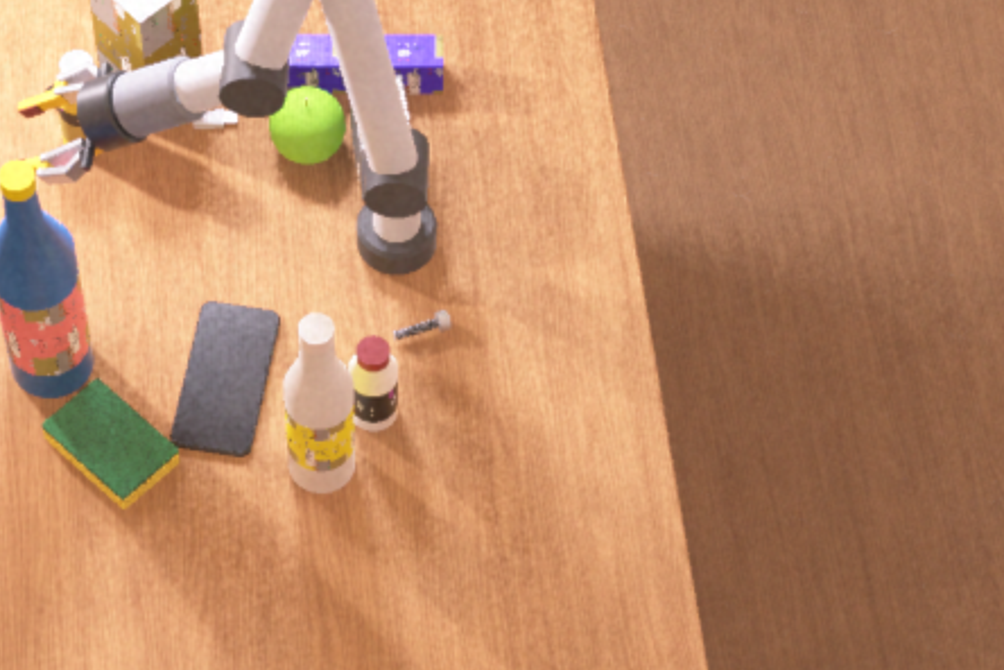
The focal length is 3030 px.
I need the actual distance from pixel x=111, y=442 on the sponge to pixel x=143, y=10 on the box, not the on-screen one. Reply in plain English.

About 1.3 ft, straight-line.

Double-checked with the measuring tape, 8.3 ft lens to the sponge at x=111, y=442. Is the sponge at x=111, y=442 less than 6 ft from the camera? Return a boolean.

False

